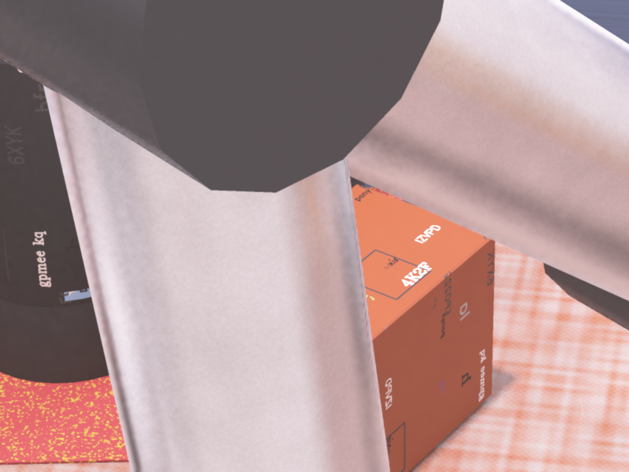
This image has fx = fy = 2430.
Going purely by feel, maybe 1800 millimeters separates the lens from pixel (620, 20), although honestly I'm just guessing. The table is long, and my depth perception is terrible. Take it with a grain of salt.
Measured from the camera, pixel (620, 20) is 1421 millimeters away.
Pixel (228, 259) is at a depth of 508 millimeters.
